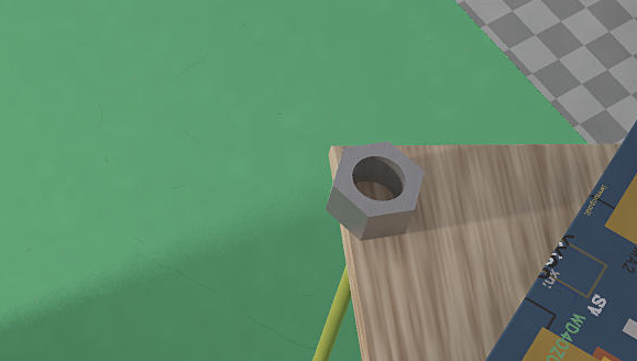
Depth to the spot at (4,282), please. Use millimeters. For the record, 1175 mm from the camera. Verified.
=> 1175
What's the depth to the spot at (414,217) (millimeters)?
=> 850
